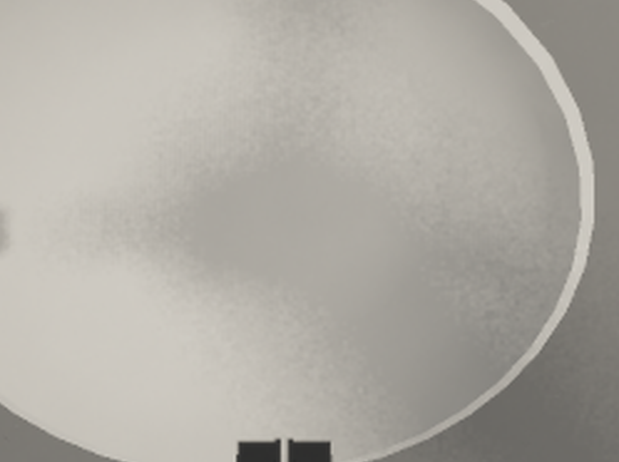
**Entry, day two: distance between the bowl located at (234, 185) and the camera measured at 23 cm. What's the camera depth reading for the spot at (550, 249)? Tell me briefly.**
That's 21.4 cm.

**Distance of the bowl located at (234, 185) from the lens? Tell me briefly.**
The answer is 23 cm.

